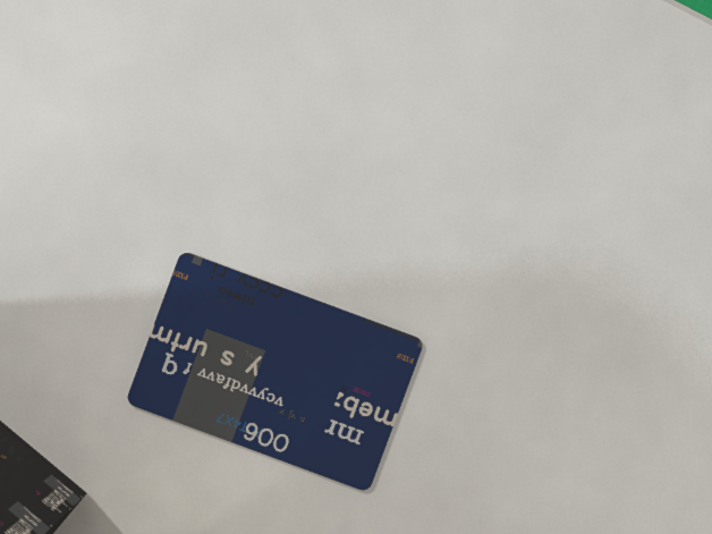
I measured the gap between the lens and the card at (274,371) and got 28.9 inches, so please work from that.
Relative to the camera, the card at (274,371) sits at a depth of 28.9 inches.
